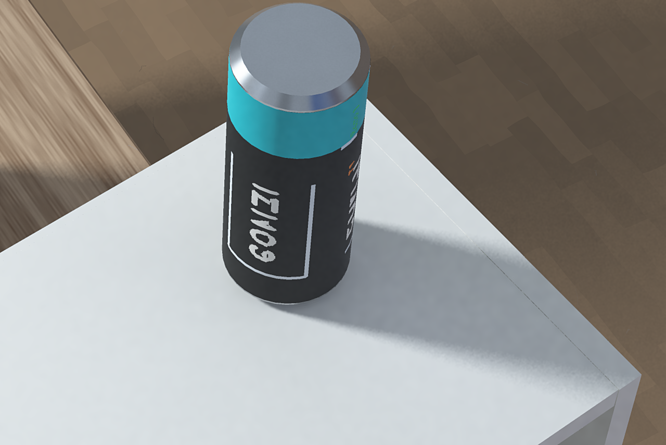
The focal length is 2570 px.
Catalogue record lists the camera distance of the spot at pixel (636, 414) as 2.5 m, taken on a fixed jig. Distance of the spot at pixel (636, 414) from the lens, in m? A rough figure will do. 2.5
